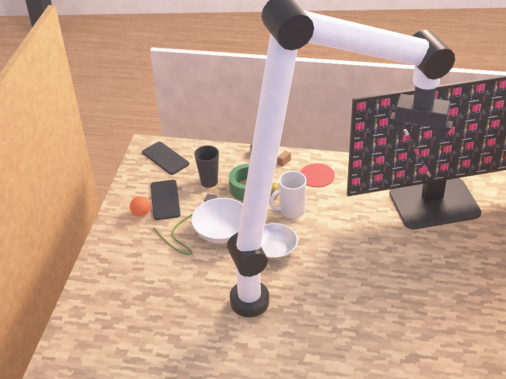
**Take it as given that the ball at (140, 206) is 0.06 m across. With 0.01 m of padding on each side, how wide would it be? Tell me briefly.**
That would be 0.08 m.

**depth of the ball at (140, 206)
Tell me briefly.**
2.46 m from the camera.

